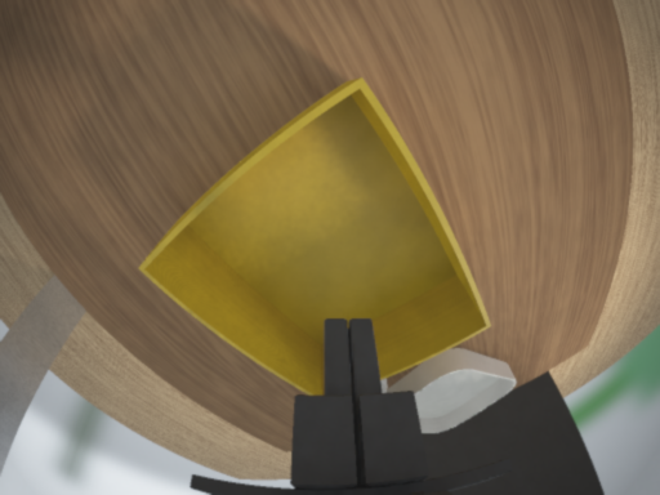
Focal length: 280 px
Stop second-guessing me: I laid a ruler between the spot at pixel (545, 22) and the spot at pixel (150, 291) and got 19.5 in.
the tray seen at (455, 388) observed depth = 16.5 in
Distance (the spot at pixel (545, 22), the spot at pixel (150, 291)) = 19.5 in
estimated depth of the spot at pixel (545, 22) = 5.4 in
